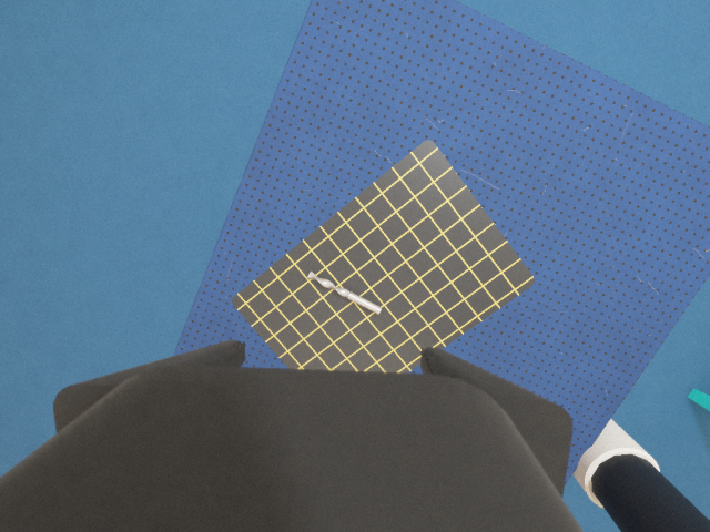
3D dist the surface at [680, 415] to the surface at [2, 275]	2749mm
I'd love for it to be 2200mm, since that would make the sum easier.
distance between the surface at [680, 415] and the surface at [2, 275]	2749mm
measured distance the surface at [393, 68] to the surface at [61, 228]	1573mm
